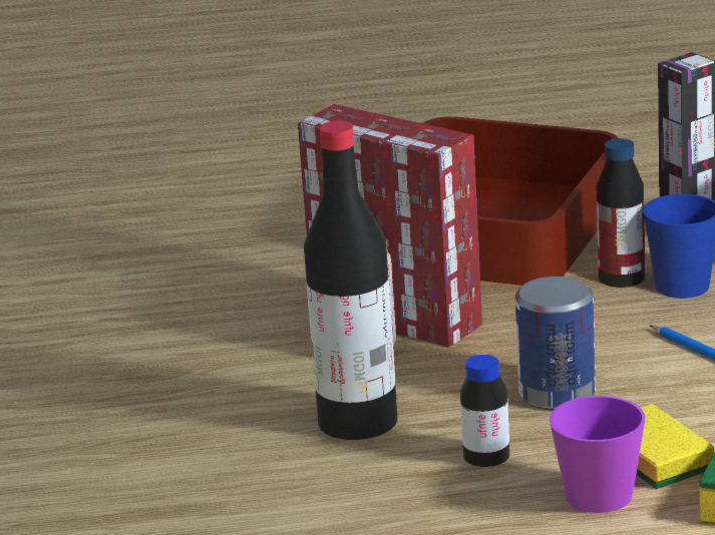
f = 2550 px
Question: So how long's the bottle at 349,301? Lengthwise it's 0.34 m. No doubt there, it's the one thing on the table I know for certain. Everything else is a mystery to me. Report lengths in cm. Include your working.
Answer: Physical span: about 34.0 cm (given)
There's nothing to calculate: the length is 34.0 cm.
